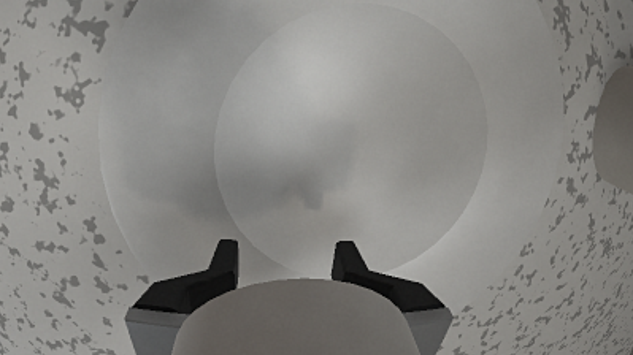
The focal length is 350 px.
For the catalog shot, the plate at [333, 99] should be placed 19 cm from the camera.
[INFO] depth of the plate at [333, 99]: 16 cm
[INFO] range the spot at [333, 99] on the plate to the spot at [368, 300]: 10 cm
